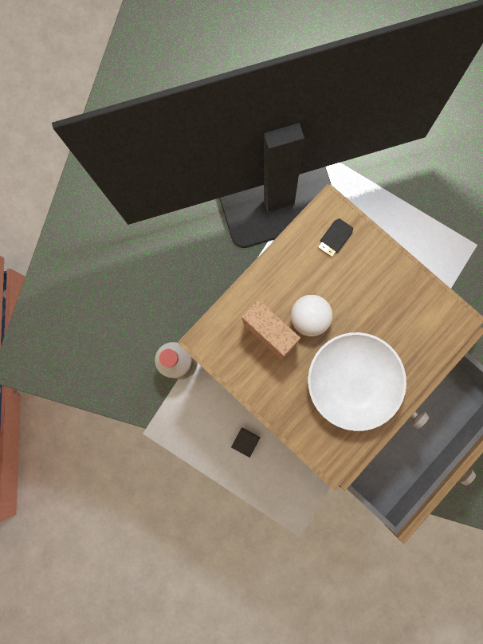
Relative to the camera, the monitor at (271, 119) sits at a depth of 77 cm.
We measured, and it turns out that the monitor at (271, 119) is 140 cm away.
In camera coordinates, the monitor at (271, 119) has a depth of 140 cm.
